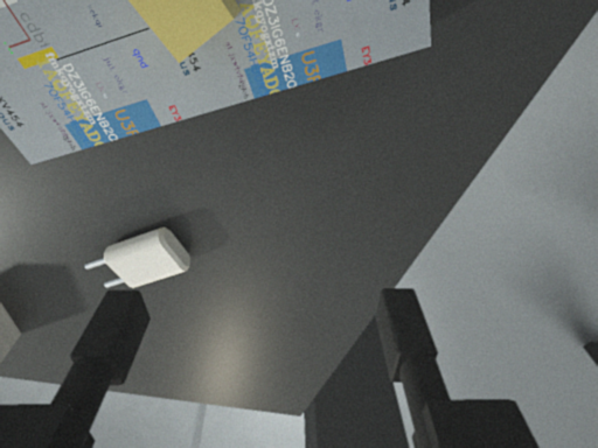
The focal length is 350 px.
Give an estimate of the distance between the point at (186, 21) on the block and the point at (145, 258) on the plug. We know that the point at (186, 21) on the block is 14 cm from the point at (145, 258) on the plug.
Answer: 14 cm
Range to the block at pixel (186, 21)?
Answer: roughly 11.2 cm
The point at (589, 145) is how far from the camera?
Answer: roughly 117.8 cm
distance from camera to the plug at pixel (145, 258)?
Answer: roughly 20.9 cm
